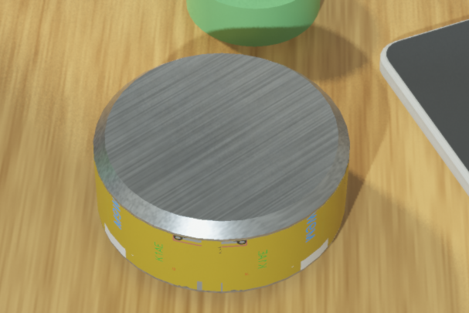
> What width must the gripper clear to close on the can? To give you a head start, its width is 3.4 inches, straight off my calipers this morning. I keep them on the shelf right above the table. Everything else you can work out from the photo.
3.4 inches wide.
